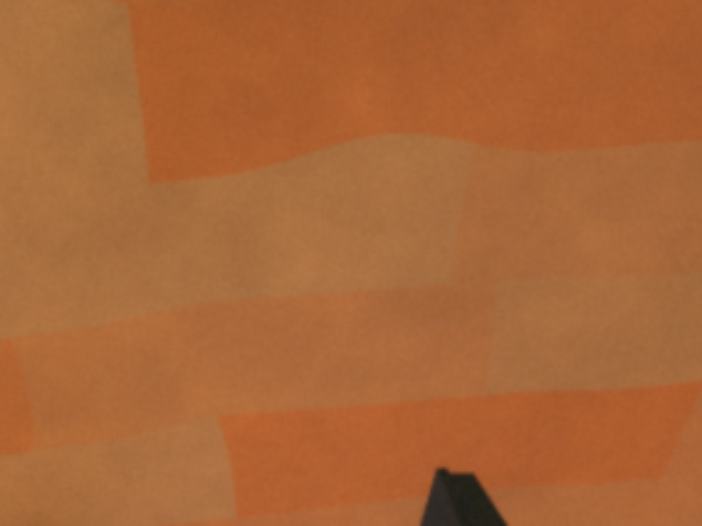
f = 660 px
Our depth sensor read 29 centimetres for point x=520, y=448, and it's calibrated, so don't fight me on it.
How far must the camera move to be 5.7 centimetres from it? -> 23.3 centimetres
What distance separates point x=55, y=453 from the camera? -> 23.5 centimetres
